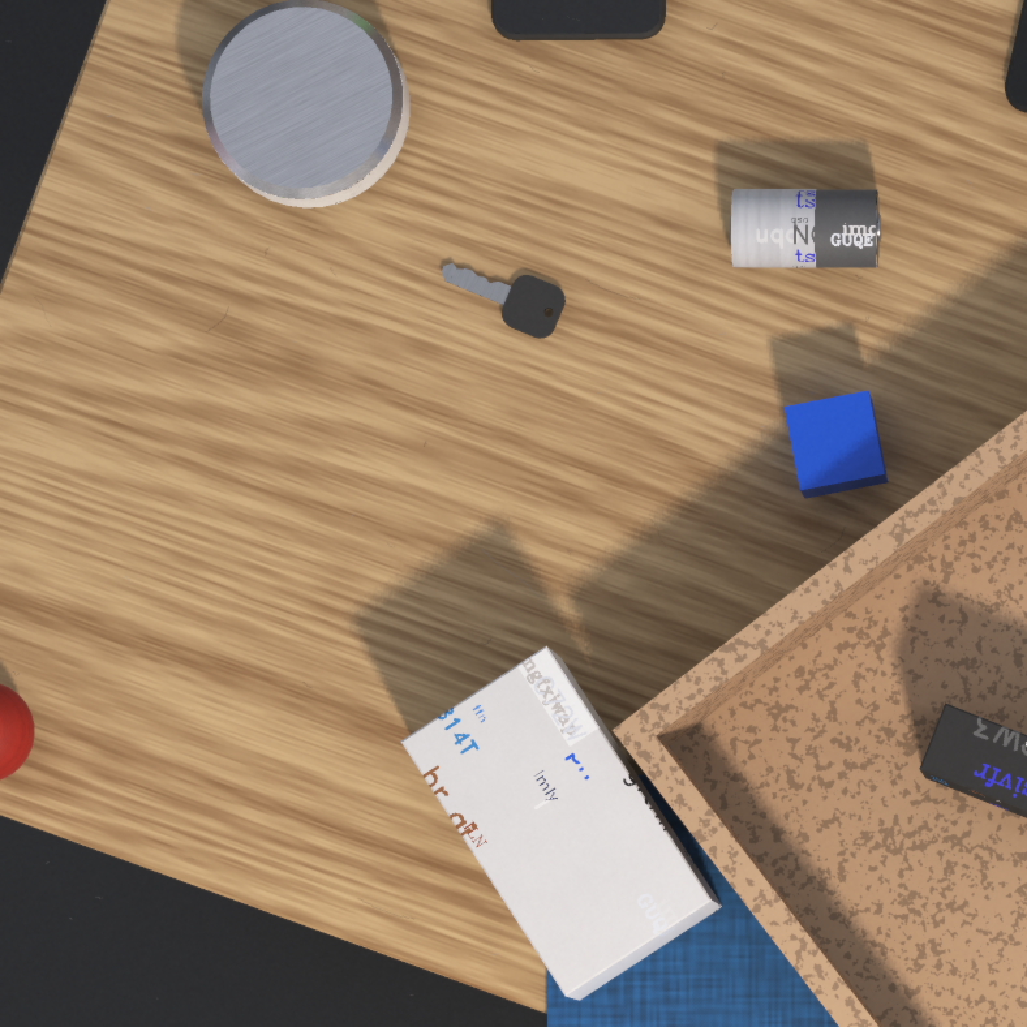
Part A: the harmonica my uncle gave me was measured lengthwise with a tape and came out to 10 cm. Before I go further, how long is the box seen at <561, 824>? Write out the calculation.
Distance ~ 286.2 cm
Edge pixels: (475, 692), (647, 956)
Span in pixels = sqrt((647 - 475)**2 + (956 - 692)**2) = 315 px
Focal length ~ 6990 px
True span = distance * span in pixels / focal length = 286.2 * 315 / 6990 = 12.9 cm
